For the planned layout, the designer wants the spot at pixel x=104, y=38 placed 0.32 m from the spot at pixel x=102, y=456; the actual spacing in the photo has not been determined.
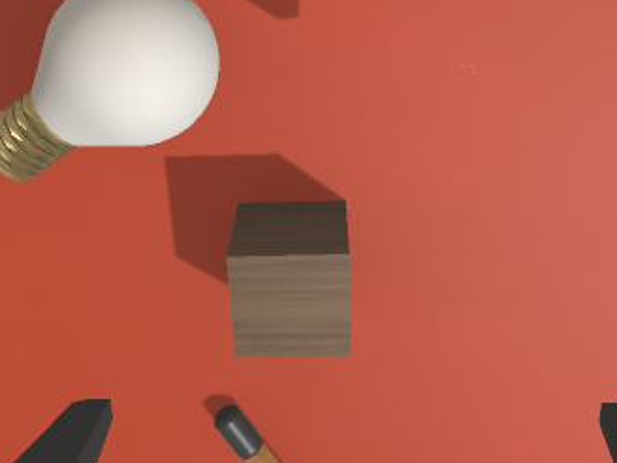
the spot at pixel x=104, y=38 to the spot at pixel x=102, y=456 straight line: 0.12 m
